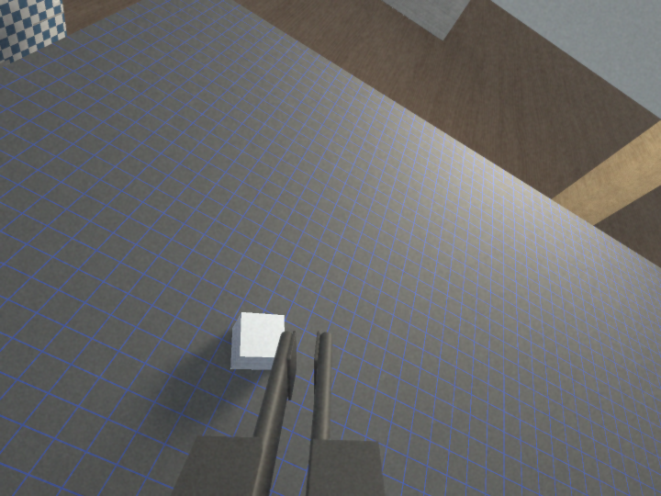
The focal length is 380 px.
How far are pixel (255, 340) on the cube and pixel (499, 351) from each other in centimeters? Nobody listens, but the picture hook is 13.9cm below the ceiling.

~25.8cm

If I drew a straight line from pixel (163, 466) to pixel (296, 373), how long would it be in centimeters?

~10.1cm

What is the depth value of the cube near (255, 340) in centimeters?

~25cm

